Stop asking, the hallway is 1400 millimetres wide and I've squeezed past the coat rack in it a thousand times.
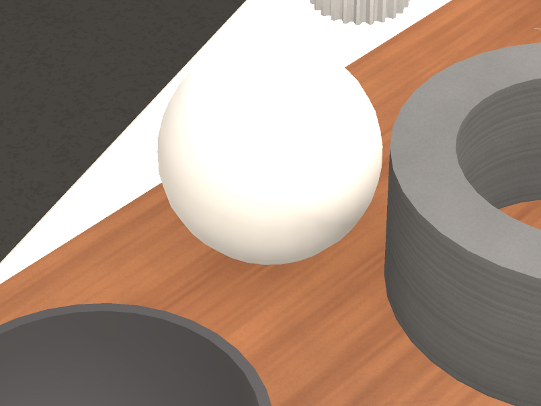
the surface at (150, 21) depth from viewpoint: 2222 millimetres.
